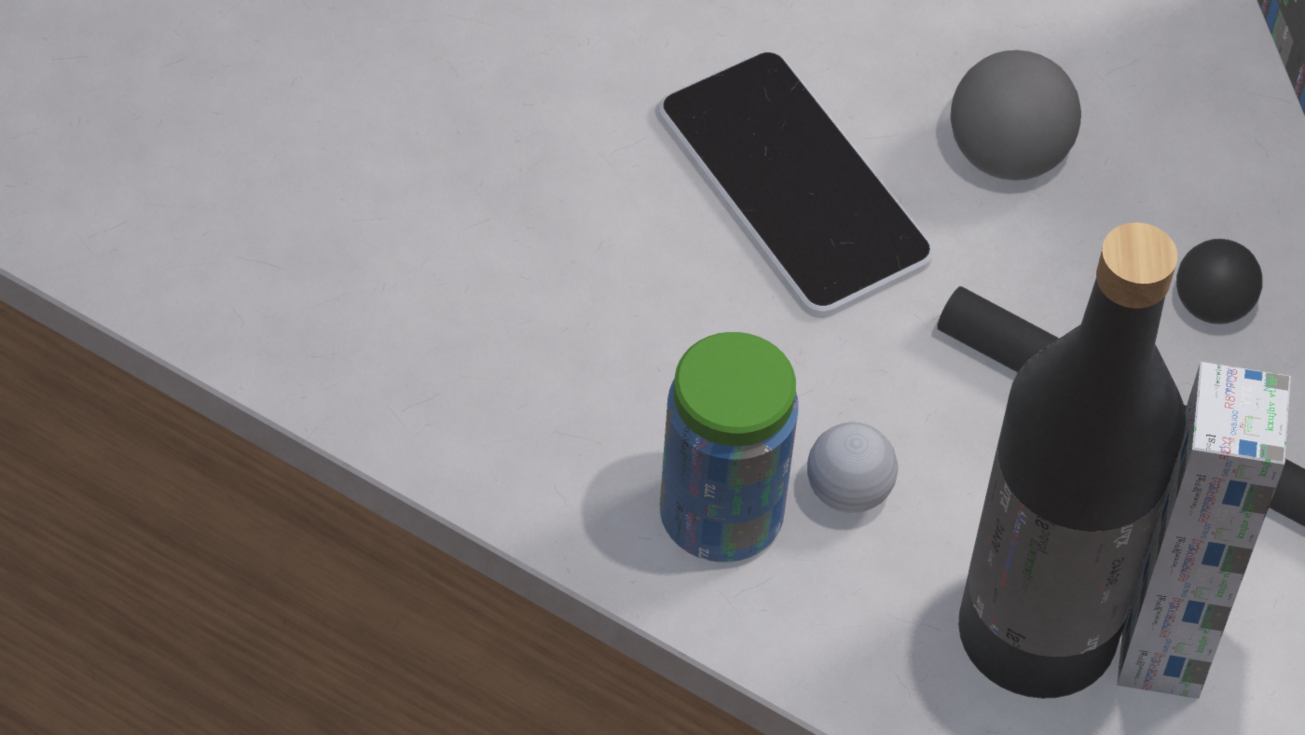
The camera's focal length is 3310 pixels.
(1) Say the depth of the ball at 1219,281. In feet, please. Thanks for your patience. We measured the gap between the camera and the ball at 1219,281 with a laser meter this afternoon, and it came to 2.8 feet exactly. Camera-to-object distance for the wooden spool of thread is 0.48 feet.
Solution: The camera is 2.8 feet from the ball at 1219,281.
